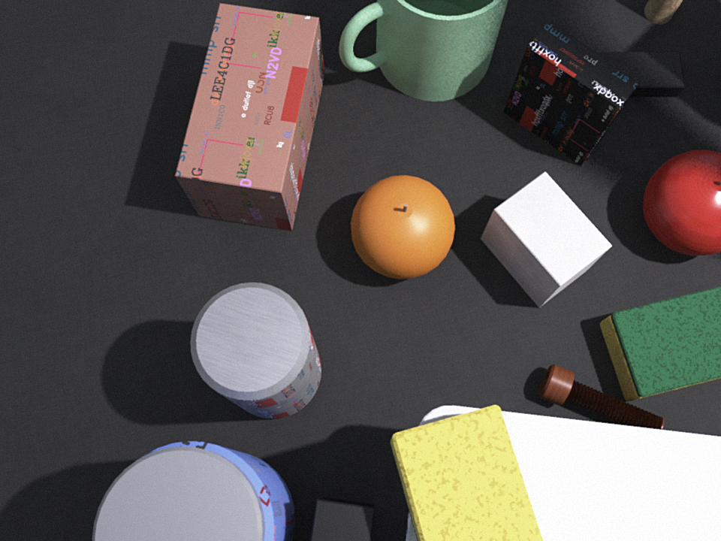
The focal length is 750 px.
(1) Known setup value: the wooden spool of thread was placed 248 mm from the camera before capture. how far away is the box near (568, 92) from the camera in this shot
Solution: 507 mm
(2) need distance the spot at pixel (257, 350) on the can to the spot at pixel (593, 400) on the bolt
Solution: 237 mm
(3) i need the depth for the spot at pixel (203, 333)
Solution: 413 mm
